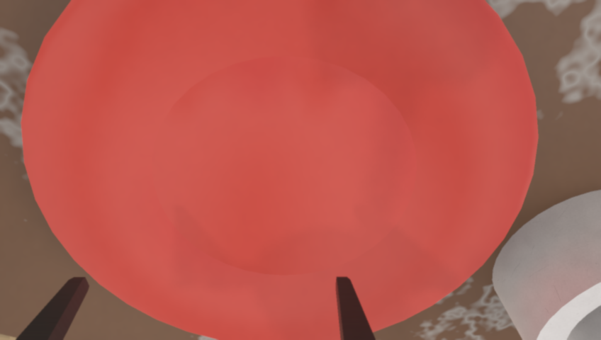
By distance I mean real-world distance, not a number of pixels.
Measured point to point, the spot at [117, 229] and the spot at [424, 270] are 0.164 metres apart.
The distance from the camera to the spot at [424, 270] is 0.214 metres.
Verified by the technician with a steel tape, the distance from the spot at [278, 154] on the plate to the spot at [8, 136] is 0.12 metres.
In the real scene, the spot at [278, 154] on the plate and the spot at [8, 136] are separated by 0.12 metres, point to point.
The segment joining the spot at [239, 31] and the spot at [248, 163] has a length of 0.06 metres.
